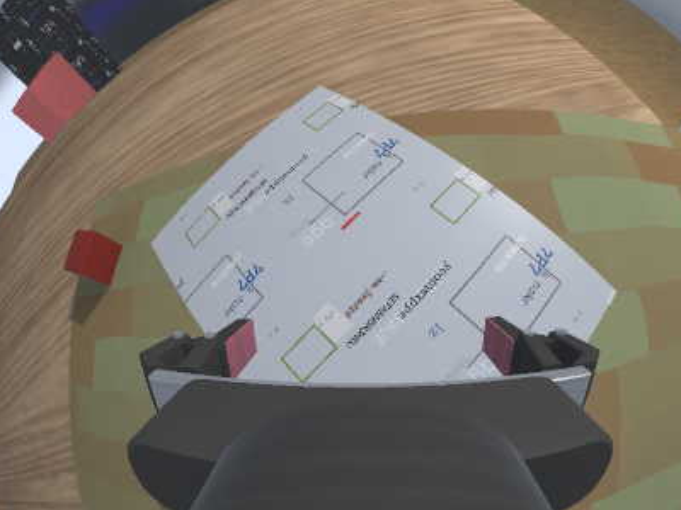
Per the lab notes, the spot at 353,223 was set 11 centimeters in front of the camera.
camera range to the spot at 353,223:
11 centimeters
